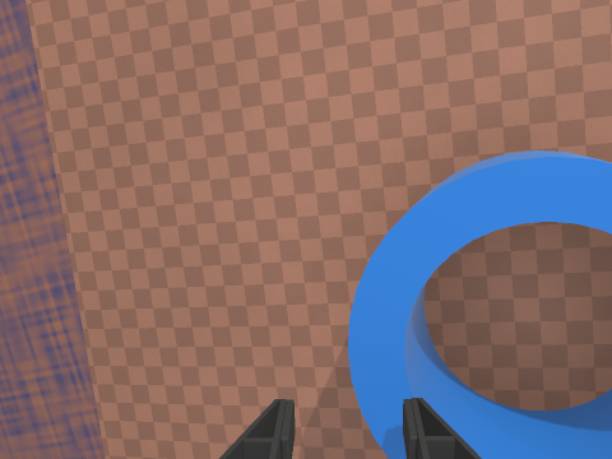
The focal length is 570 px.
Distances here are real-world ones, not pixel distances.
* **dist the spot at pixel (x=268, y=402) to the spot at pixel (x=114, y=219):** 0.1 m.
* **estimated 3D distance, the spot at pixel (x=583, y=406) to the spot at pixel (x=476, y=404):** 0.04 m.
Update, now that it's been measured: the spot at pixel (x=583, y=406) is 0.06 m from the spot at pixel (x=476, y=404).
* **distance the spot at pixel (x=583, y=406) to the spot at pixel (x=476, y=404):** 0.06 m.
